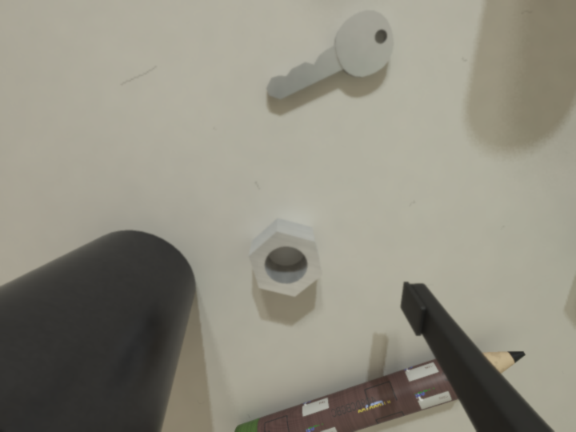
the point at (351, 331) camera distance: 14.3 centimetres
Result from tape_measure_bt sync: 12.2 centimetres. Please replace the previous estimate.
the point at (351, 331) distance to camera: 12.2 centimetres
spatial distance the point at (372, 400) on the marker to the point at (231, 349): 6.1 centimetres
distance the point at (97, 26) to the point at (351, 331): 13.3 centimetres
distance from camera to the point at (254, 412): 14 centimetres
